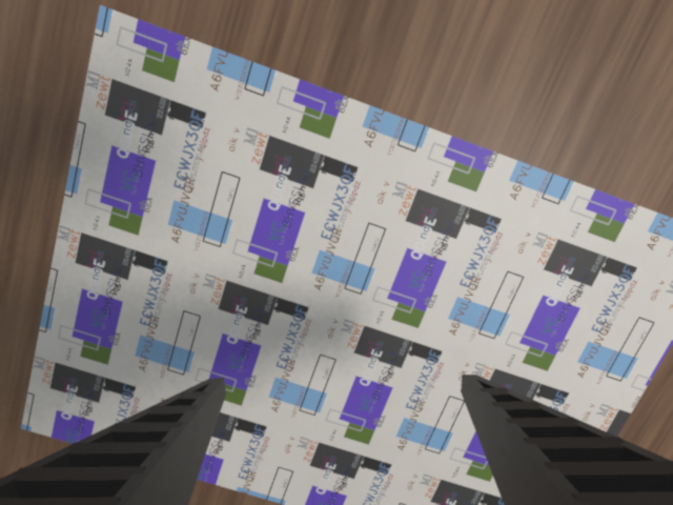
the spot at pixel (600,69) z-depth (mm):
155
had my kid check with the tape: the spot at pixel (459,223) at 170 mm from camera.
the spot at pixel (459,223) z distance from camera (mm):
170
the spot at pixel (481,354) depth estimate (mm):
184
